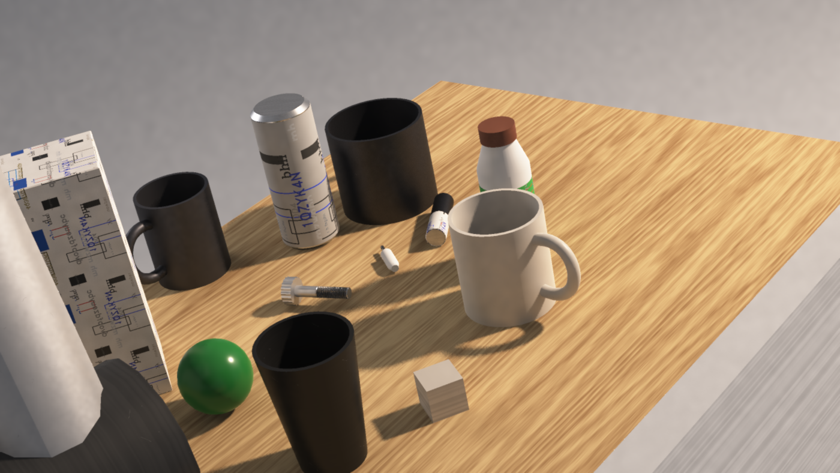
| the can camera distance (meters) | 1.171 |
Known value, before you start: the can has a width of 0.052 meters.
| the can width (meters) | 0.052 |
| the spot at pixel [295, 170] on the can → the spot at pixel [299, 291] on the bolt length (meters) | 0.113 |
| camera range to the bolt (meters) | 1.125 |
